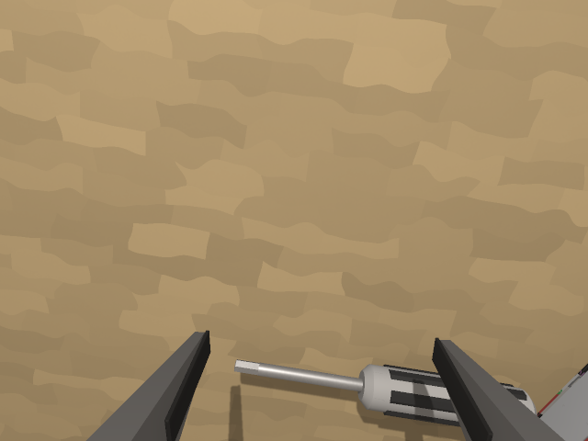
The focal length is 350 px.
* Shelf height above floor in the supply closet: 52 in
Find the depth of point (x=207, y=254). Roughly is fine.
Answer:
6 in
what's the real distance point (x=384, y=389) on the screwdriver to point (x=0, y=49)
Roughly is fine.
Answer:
8 in
